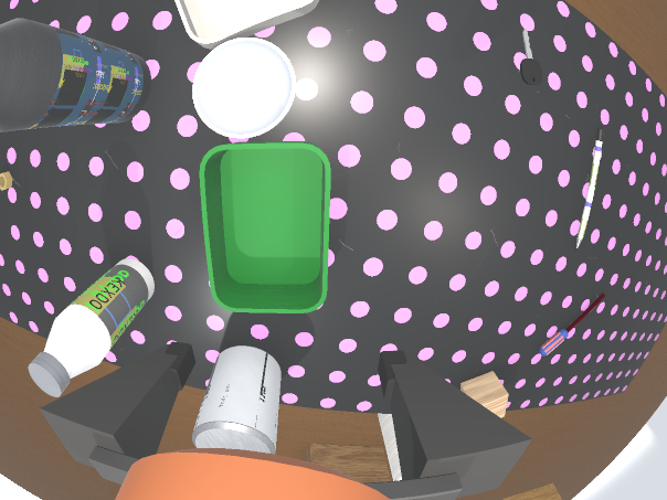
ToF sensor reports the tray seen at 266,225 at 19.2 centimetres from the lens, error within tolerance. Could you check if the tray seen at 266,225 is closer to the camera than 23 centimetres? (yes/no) Yes
